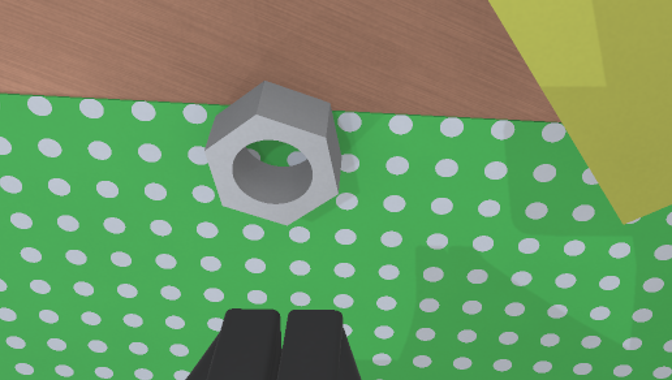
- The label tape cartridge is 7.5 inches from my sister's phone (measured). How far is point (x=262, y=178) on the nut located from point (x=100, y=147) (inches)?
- 1.5 inches
